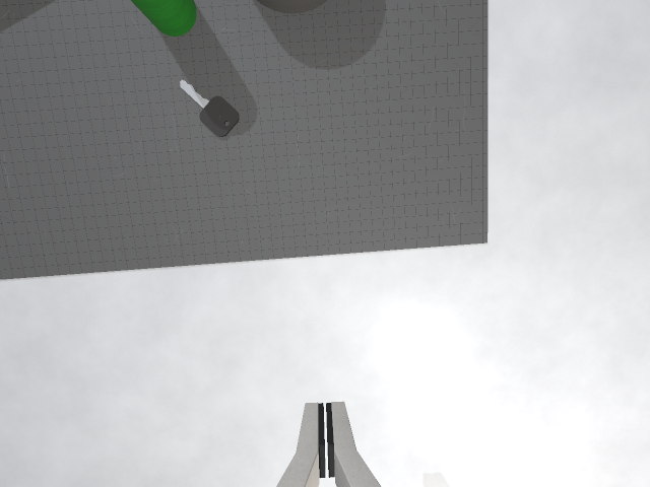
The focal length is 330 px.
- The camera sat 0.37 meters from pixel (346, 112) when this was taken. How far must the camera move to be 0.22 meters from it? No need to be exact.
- 0.15 meters
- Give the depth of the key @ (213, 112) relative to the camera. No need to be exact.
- 0.36 meters
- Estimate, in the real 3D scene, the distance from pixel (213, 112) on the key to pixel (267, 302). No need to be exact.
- 0.23 meters
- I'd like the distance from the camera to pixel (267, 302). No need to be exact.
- 0.4 meters
